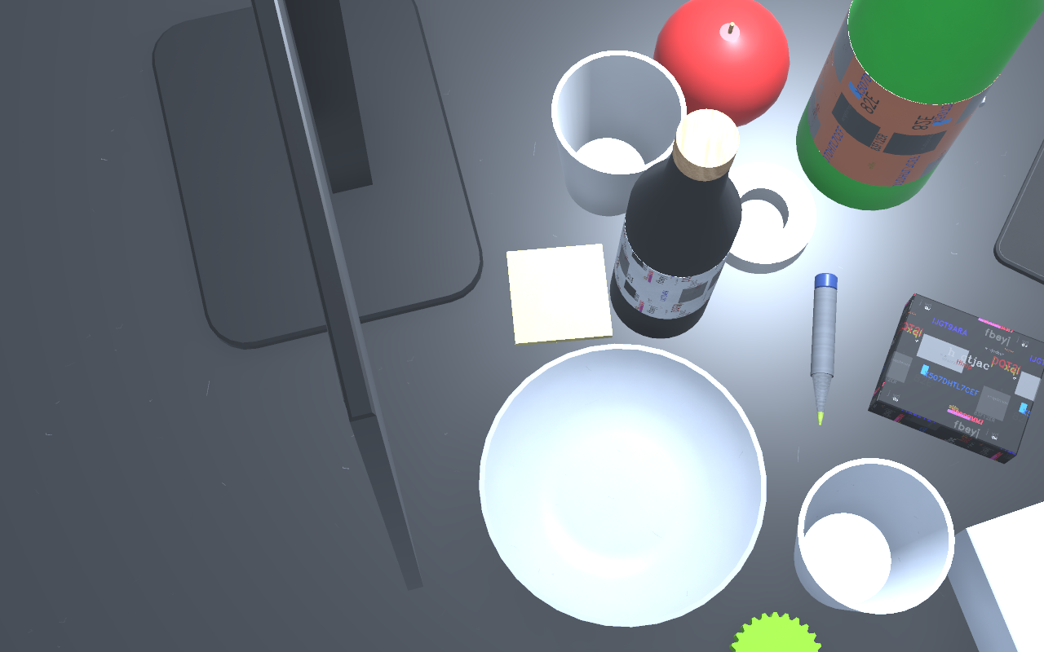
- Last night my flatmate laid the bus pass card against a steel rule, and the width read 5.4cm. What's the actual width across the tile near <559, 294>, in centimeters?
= 5.8
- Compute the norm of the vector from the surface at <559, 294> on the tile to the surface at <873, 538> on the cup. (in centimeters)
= 23.3
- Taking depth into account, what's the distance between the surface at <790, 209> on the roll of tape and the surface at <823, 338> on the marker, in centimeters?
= 8.2
